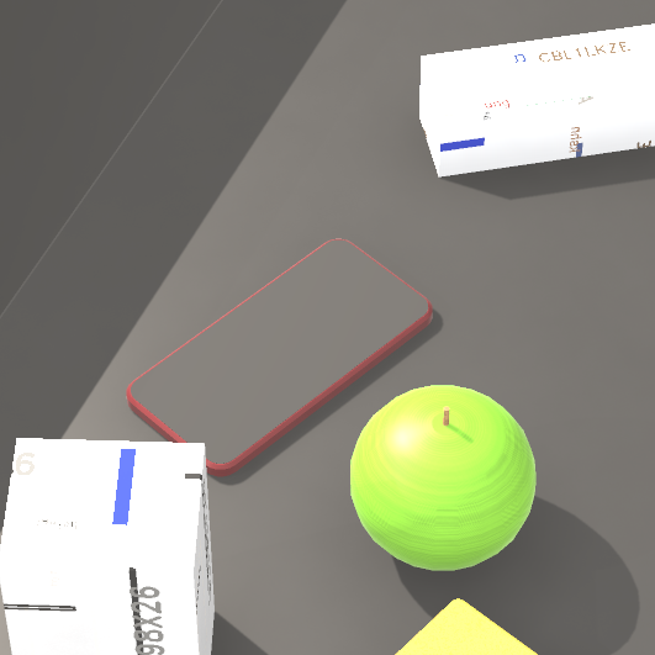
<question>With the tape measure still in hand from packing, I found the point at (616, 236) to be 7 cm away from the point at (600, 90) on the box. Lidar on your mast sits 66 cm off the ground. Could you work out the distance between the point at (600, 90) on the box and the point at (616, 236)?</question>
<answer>7 cm</answer>
